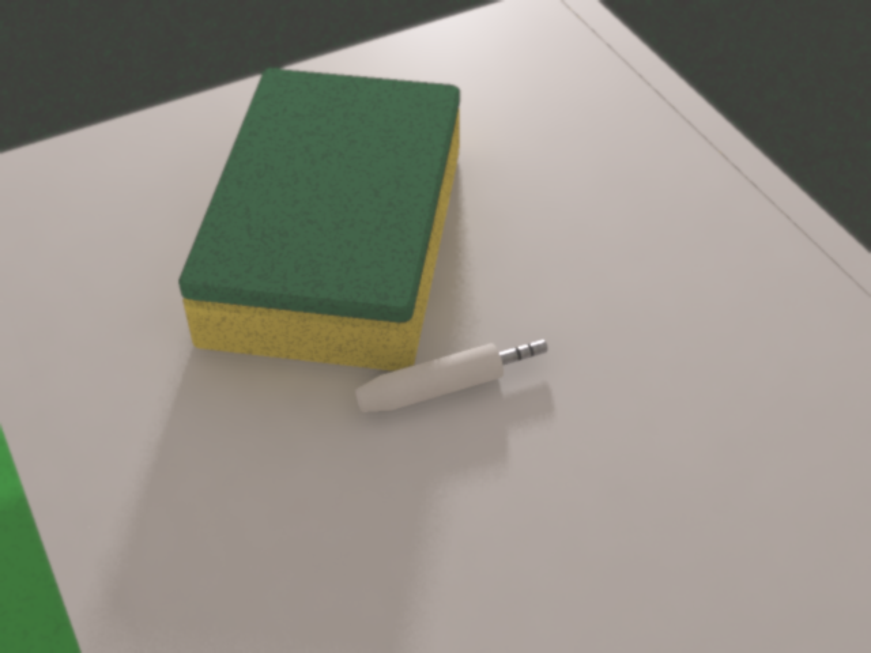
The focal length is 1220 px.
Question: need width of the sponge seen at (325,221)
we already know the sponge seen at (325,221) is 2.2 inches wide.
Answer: 2.2 inches wide.

